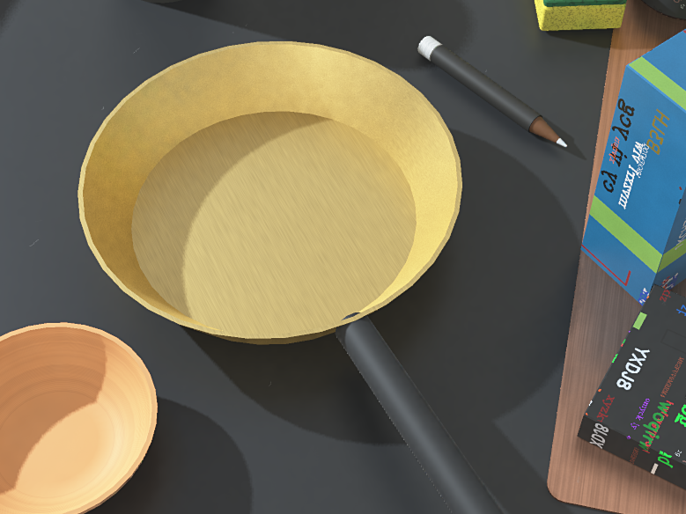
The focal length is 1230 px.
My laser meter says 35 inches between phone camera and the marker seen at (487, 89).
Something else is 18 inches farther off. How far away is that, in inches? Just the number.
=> 53
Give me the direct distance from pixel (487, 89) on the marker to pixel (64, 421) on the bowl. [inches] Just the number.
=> 14.9
